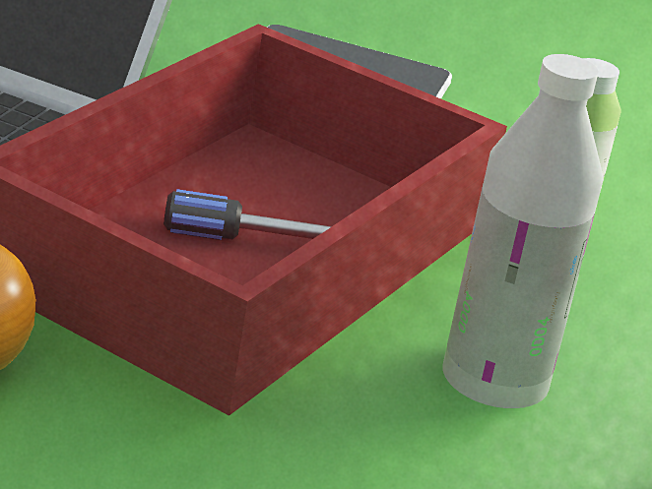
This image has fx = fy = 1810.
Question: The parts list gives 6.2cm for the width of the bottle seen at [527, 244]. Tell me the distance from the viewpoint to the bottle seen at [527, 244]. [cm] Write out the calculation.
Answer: True size = 6.2 cm (as stated)
Edge pixels: (476, 218), (586, 243)
Apparent size = √((586 − 476)² + (243 − 218)²) = 113 px
Depth = focal length × true size ÷ apparent size = 1810 × 6.2 ÷ 113 = 99.3 cm
